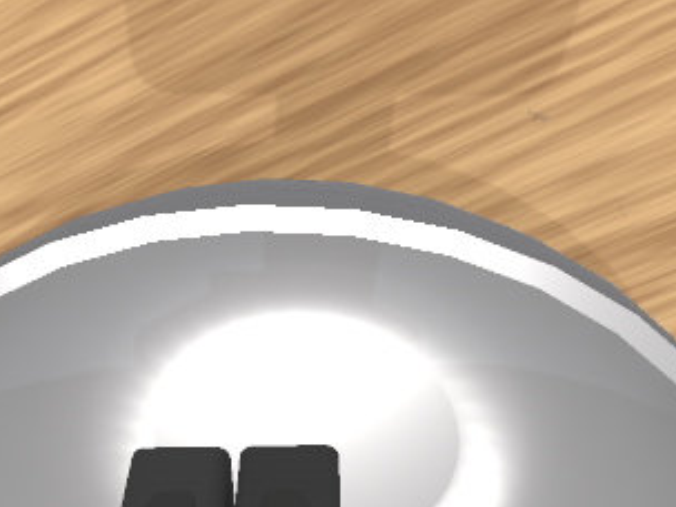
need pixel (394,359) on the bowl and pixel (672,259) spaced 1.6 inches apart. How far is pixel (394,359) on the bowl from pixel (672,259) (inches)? As the crow flies, pixel (394,359) on the bowl to pixel (672,259) is 1.7 inches.
